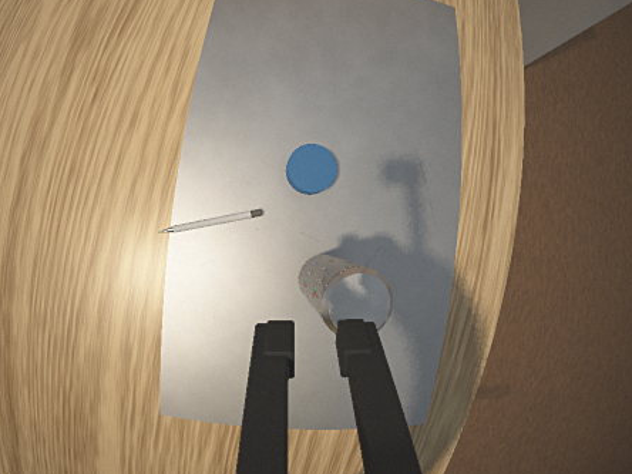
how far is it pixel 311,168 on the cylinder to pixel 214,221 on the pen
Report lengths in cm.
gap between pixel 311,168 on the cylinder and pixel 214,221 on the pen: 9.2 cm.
9.2
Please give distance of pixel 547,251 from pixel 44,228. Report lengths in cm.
150
